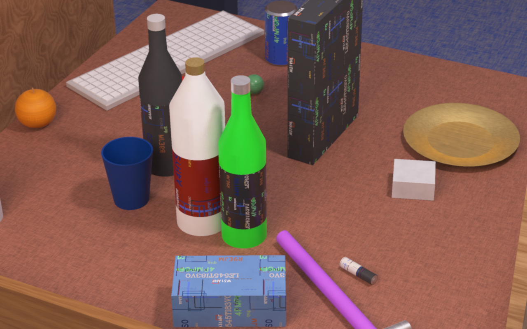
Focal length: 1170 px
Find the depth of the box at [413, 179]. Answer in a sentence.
I'd estimate 2.03 metres.
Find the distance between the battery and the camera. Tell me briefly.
Roughly 1.87 metres.
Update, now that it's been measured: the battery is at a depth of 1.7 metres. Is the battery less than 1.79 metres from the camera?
Yep.
